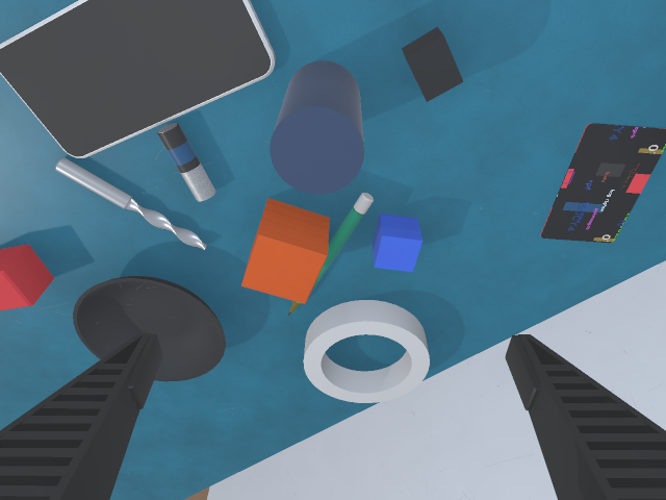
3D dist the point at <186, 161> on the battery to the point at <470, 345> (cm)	28
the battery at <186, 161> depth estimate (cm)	28
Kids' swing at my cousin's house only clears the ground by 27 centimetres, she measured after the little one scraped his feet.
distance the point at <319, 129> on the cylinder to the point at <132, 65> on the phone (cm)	13
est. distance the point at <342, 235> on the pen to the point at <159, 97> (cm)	14
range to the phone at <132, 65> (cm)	25
